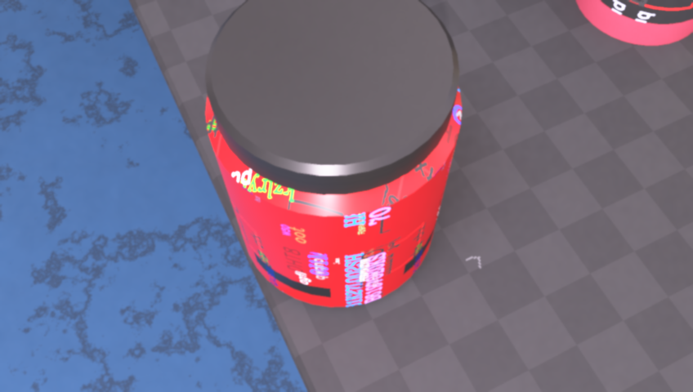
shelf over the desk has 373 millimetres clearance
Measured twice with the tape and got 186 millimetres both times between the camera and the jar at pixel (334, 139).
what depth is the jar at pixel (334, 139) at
186 millimetres
